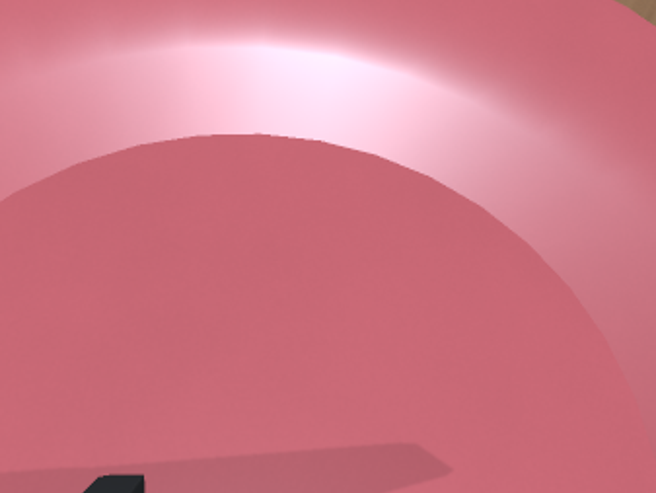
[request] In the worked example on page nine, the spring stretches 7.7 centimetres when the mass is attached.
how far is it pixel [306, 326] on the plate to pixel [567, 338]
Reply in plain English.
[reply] roughly 4.8 centimetres
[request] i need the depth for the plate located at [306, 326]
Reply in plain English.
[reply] Its depth is about 16.3 centimetres.
